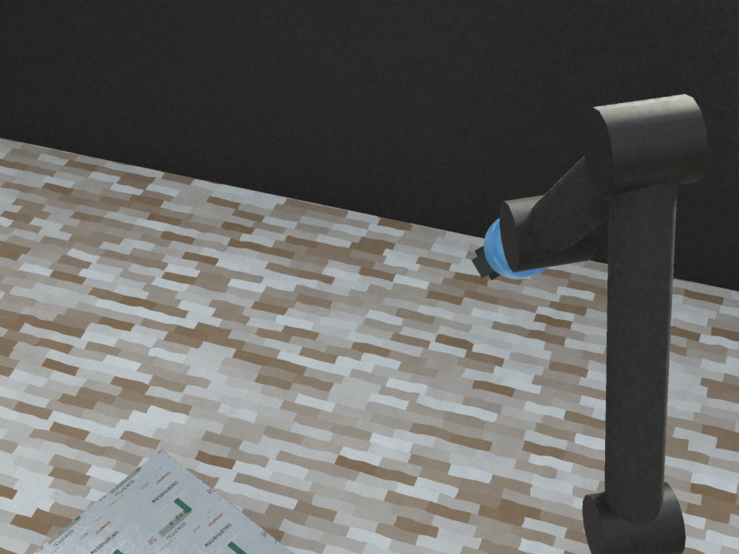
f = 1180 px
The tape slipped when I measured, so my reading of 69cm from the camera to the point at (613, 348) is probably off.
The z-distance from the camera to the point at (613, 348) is 82.5cm.
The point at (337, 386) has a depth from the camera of 122.9cm.
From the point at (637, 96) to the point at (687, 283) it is 24.9cm.
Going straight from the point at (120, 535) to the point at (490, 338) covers 44.8cm.
